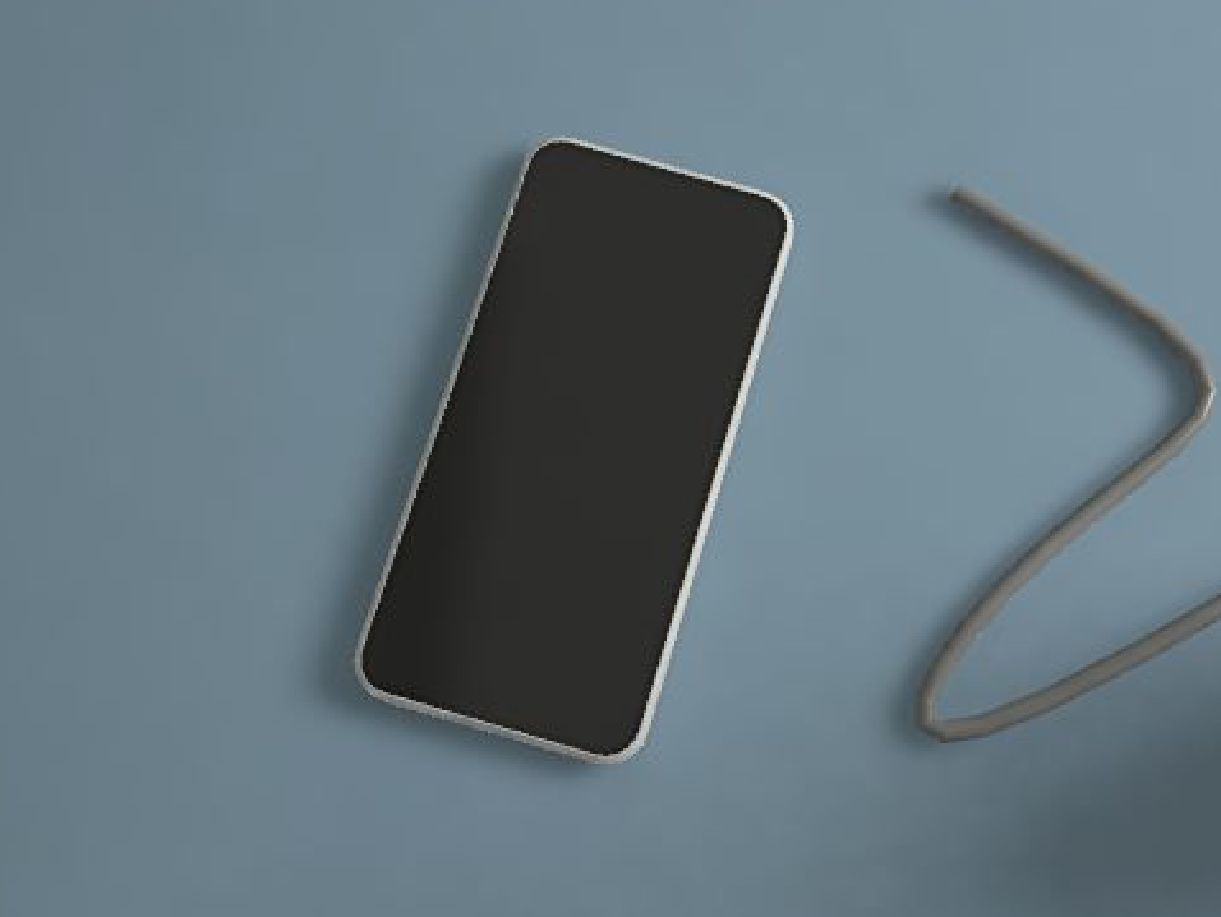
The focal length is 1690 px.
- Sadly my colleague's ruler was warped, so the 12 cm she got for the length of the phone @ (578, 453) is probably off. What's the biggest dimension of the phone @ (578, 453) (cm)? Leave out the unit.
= 15.9
